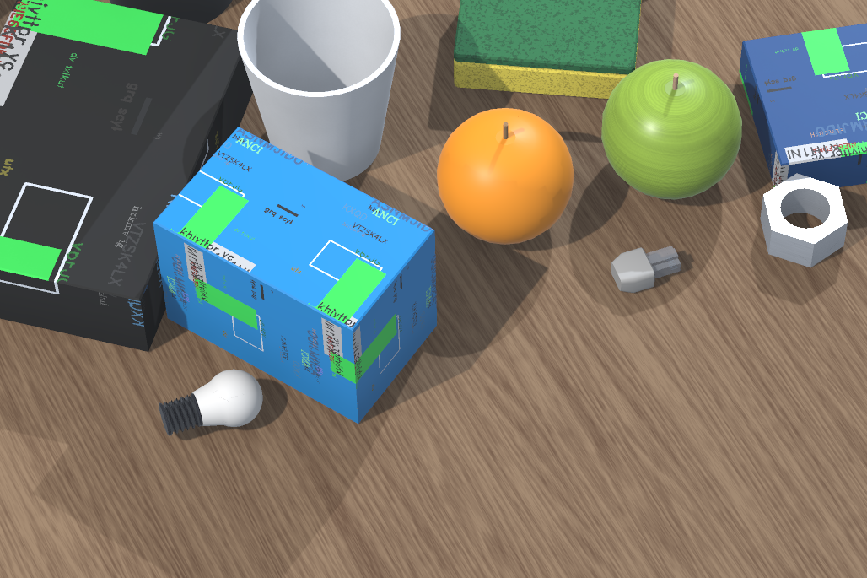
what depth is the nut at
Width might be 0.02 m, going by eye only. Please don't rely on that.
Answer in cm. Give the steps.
True size ≈ 4.3 cm
Edges: (762, 207), (845, 233)
Apparent size = √((845 − 762)² + (233 − 207)²) = 87 px
Focal length ≈ 2980 px
Distance = focal length × true size ÷ apparent size = 2980 × 4.3 ÷ 87 = 147.3 cm
